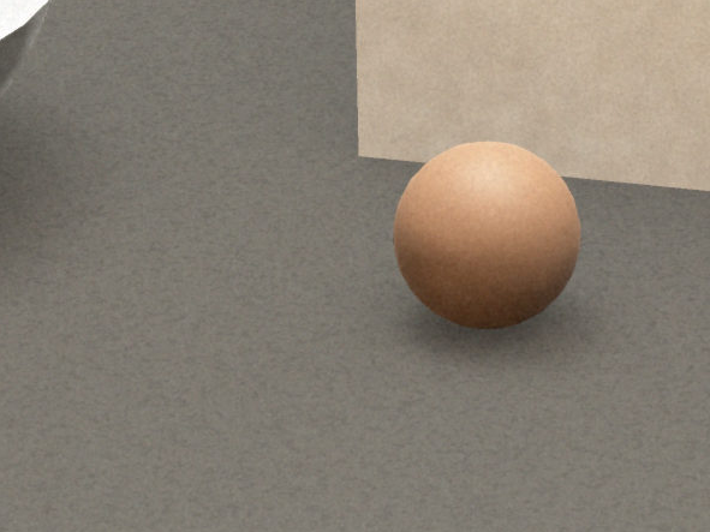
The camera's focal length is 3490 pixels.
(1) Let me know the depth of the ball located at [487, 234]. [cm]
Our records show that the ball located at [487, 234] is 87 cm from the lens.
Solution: 87 cm, as you mentioned.
